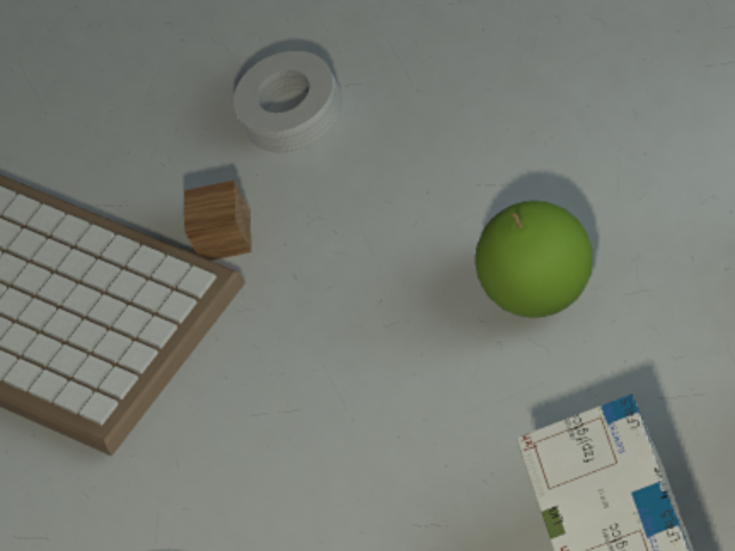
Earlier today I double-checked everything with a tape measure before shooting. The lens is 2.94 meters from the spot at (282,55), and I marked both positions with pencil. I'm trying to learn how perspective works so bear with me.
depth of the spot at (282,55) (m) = 2.94
